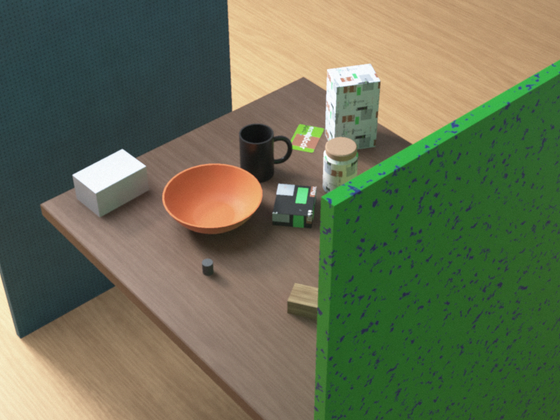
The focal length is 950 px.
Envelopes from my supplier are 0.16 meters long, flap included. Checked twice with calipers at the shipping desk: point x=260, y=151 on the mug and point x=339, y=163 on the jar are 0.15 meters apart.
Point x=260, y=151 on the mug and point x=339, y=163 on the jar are 0.15 meters apart.
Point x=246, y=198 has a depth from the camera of 1.74 meters.
